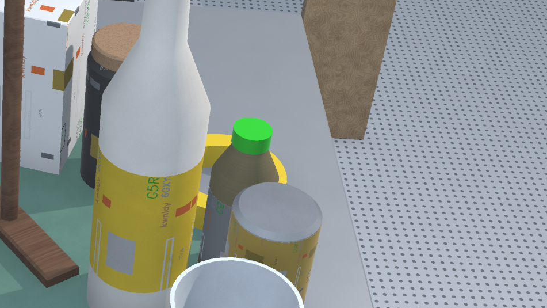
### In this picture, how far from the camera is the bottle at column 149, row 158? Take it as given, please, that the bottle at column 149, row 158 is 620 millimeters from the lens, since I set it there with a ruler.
620 millimeters

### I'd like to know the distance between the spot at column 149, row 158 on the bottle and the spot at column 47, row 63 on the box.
about 161 millimeters

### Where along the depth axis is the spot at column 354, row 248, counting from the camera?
about 785 millimeters

